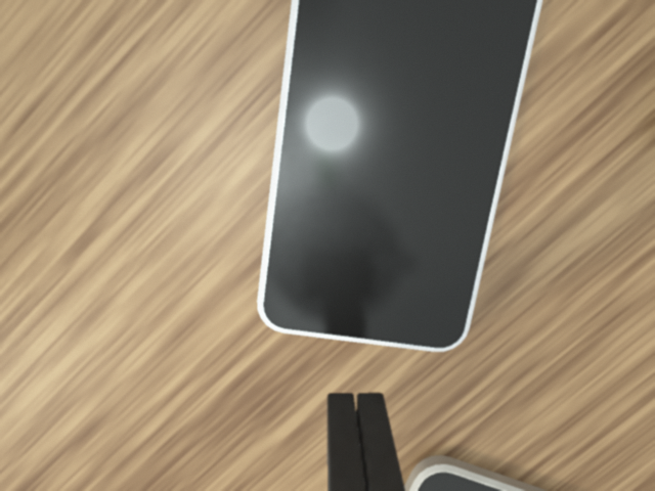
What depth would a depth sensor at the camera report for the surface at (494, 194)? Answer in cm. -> 15.5 cm
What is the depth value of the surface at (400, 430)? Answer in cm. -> 18.3 cm
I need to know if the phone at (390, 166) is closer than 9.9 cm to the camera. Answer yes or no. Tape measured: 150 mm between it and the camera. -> No
